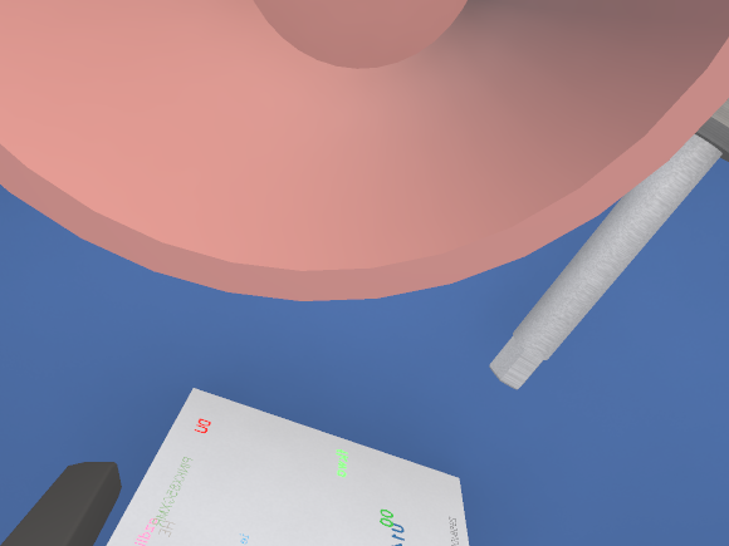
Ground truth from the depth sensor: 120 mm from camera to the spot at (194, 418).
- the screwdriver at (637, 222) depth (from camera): 96 mm
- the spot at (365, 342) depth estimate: 123 mm
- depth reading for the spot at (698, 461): 131 mm
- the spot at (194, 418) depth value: 120 mm
